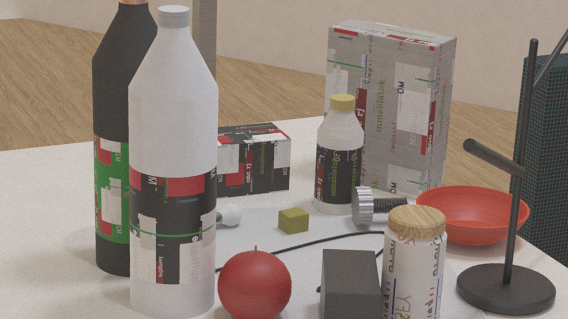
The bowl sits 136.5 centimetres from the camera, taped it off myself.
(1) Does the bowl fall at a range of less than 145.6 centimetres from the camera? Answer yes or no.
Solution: yes
